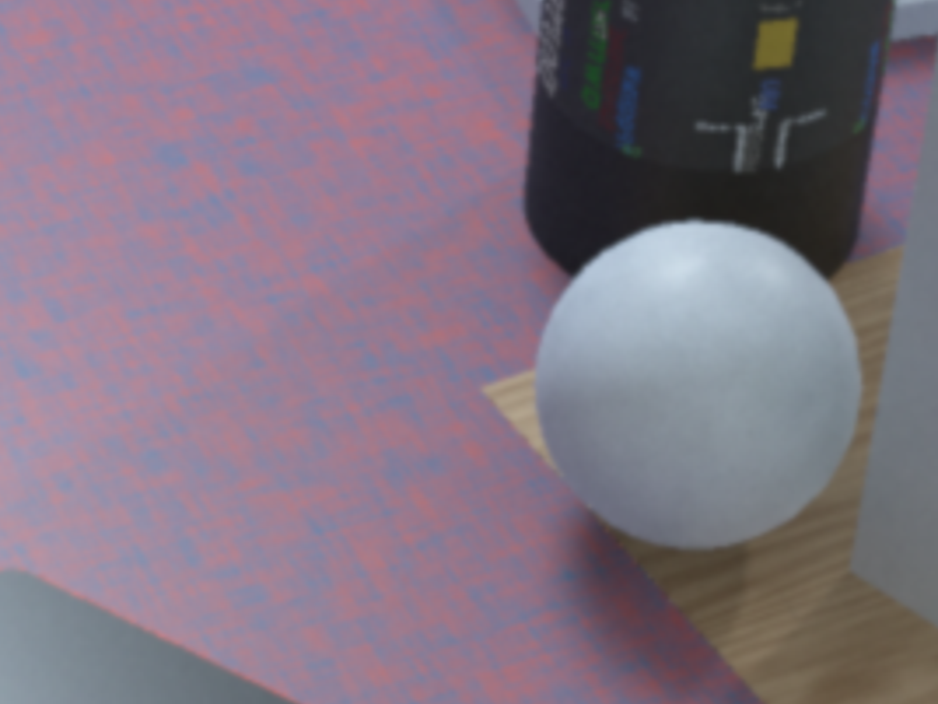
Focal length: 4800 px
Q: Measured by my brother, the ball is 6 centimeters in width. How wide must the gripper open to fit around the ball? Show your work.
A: Real size = 6.0 cm (given)
So the width is 6.0 cm.
